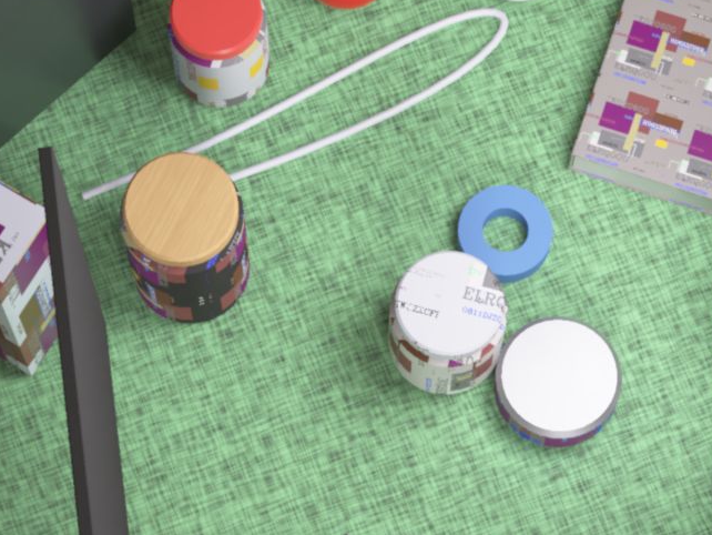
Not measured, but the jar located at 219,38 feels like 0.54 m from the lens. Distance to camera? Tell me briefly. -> Maybe 1.93 m.
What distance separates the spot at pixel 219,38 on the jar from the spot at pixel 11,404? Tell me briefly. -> Just about 0.29 m.
